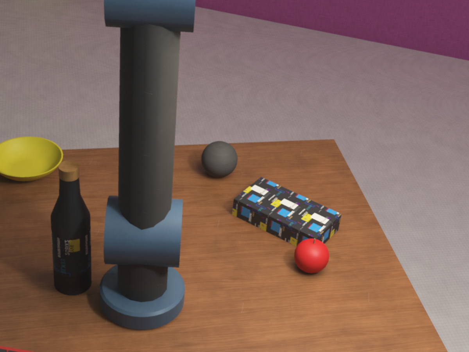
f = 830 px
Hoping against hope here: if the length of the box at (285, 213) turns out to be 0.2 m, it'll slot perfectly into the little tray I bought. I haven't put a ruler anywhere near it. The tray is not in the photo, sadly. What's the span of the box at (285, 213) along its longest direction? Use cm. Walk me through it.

Depth ~ 151.0 cm
Endpoints: (240, 193), (331, 236)
Size in the image = sqrt((331 - 240)**2 + (236 - 193)**2) = 101 px
True size = depth * size in the image / focal length = 151.0 * 101 / 830 = 18.4 cm
